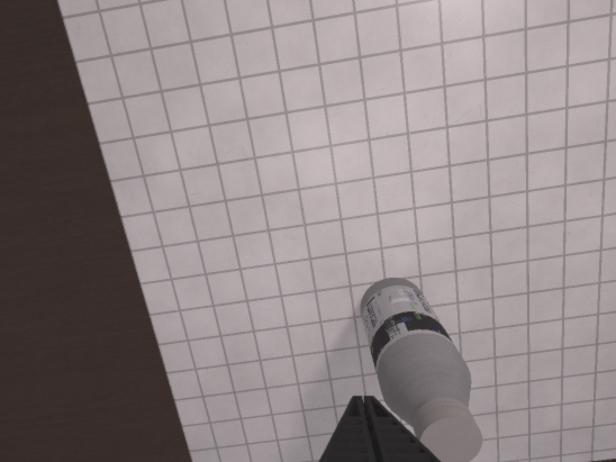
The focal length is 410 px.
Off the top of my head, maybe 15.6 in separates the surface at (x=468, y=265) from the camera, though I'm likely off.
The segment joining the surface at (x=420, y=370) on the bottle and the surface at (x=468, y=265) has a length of 5 in.
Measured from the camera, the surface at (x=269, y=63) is 10.8 in away.
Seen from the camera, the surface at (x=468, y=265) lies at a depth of 12.5 in.
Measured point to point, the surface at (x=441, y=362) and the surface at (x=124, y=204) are 9.5 in apart.
